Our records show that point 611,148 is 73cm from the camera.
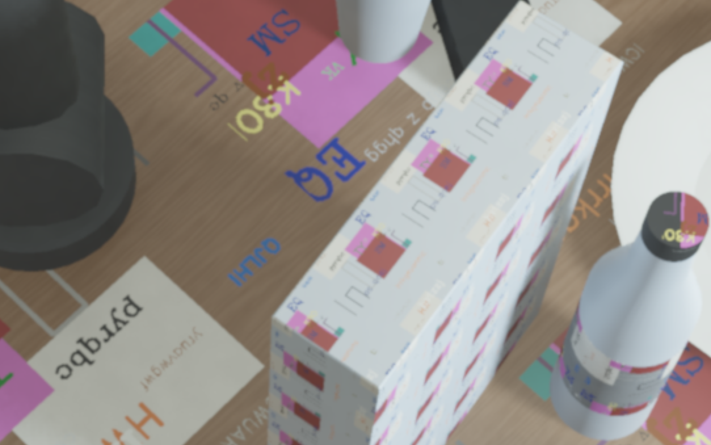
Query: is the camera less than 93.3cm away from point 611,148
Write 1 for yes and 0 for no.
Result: 1
